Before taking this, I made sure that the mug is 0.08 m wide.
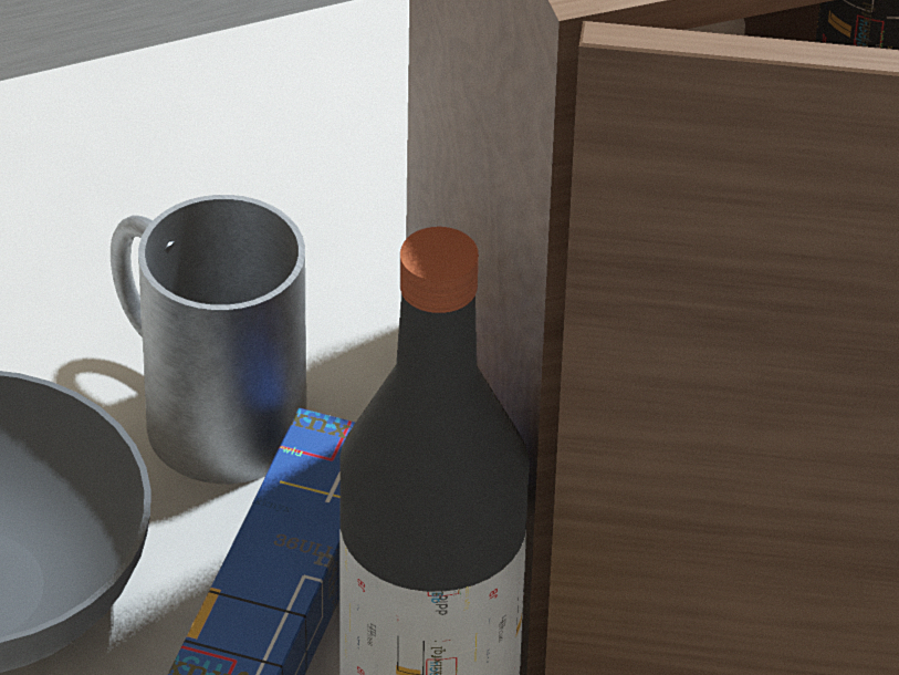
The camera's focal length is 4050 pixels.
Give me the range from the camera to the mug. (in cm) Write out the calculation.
True size = 8.0 cm (given)
Edge pixels: (142, 340), (305, 337)
Apparent size = sqrt((305 - 142)^2 + (340 - 337)^2) = 163 px
Depth = focal length * true size / apparent size = 4050 * 8.0 / 163 = 198.8 cm
